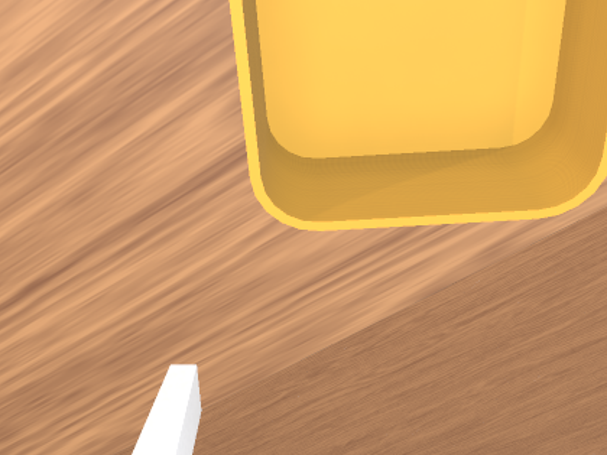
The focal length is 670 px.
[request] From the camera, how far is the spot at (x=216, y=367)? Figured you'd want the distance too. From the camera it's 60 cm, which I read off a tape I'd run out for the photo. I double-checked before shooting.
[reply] Based on your figure, 60 cm.
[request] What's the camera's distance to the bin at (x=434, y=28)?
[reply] The camera is 43.7 cm from the bin at (x=434, y=28).
